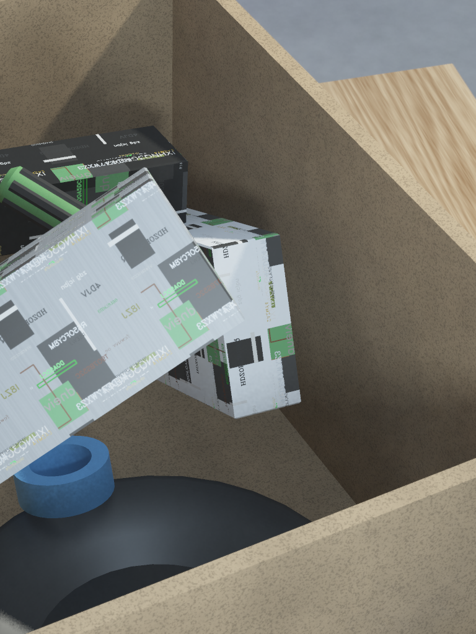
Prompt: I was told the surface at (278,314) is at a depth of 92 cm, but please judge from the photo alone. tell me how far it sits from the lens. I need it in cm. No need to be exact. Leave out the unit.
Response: 99

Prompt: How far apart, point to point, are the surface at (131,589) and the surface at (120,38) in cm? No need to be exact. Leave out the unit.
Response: 29

